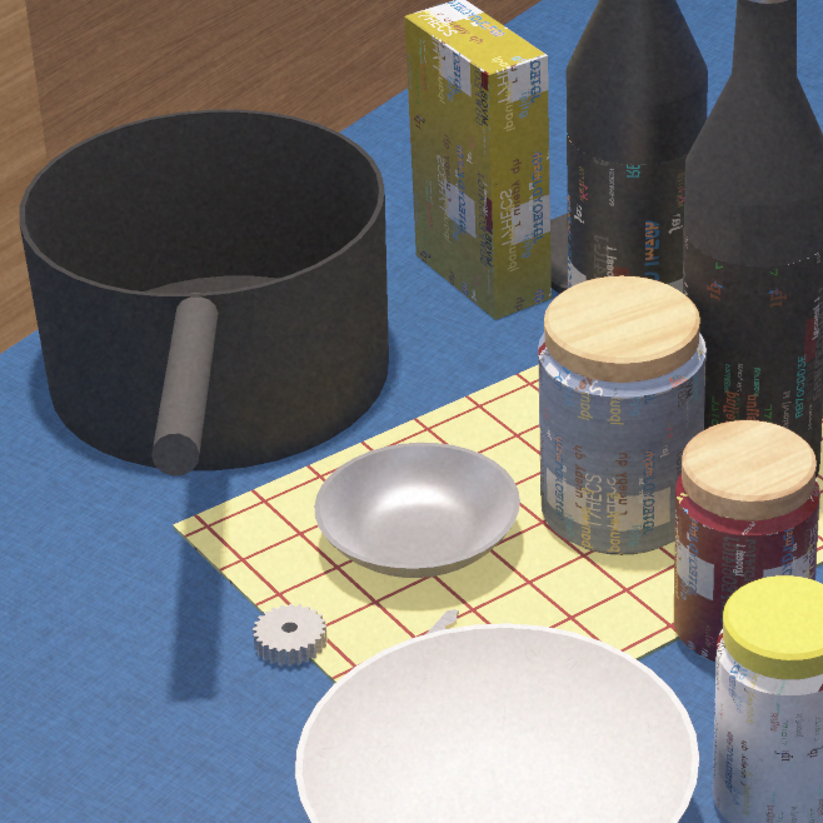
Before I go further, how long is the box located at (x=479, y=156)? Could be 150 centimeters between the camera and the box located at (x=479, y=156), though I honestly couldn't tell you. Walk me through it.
Depth ≈ 151.6 cm
Opposite edges: (474, 6), (489, 314)
Span in the image = √((489 − 474)² + (314 − 6)²) = 308 px
Focal length ≈ 2600 px
Actual span = depth × span in the image ÷ focal length = 151.6 × 308 ÷ 2600 = 18.0 cm
